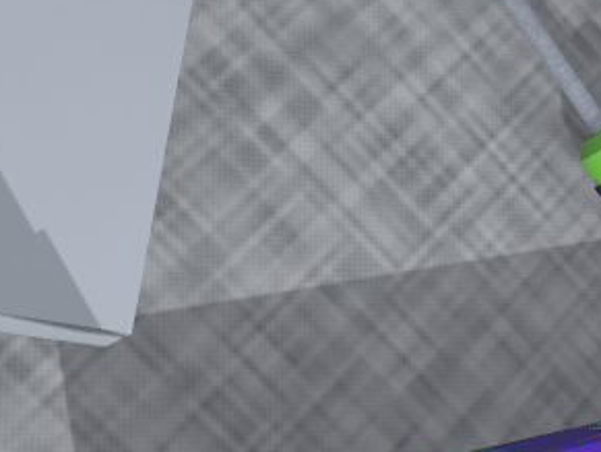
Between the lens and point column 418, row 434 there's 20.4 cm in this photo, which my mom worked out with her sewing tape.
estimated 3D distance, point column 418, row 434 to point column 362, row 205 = 4.1 cm
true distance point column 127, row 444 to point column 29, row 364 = 2 cm
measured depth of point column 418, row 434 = 20.4 cm
